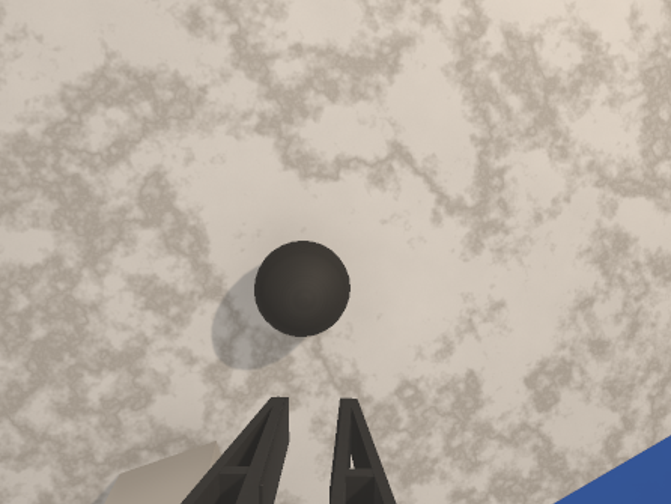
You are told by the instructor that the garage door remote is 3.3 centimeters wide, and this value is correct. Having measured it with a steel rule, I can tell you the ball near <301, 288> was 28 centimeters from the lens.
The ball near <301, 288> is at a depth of 28 centimeters.
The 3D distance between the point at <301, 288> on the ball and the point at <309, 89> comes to 12 centimeters.
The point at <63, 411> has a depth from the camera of 33 centimeters.
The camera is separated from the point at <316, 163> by 32 centimeters.
